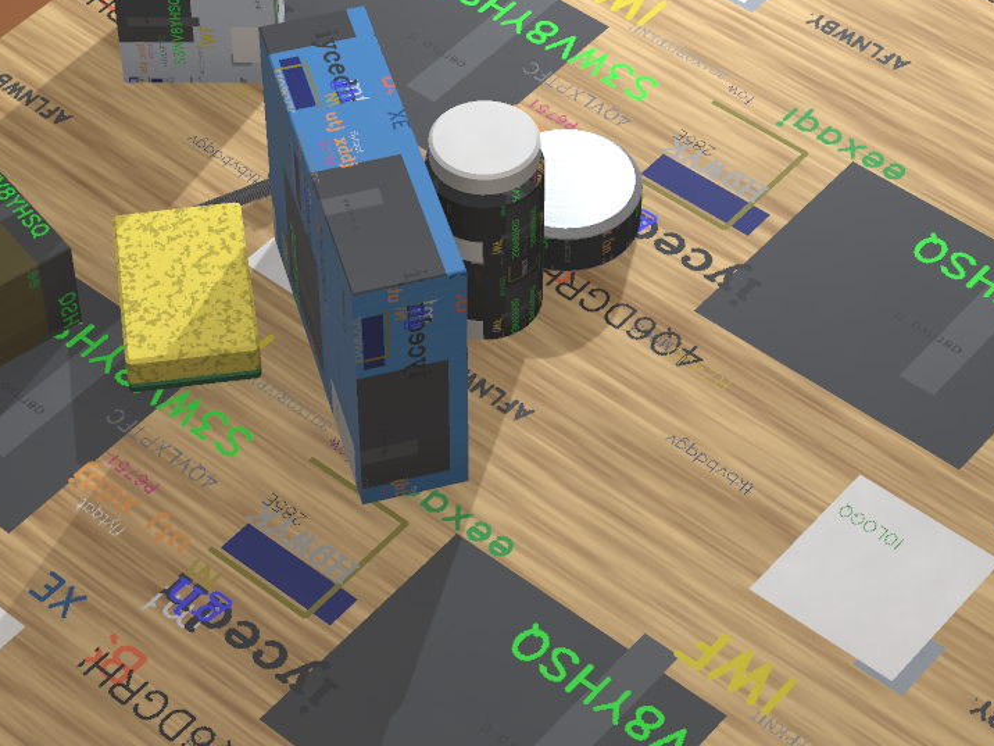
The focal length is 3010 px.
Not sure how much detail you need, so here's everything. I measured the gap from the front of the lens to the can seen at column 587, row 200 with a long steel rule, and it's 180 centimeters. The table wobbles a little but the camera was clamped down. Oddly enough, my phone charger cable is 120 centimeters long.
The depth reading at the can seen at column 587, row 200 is 180 centimeters.
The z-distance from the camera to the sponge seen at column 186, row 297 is 177 centimeters.
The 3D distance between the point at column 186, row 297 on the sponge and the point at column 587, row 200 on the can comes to 25 centimeters.
